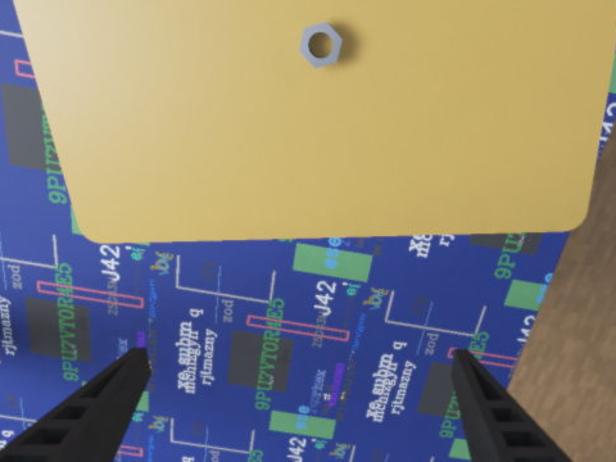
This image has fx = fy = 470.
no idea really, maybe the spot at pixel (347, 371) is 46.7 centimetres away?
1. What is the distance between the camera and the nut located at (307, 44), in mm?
approximately 310 mm
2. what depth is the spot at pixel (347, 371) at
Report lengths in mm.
approximately 432 mm
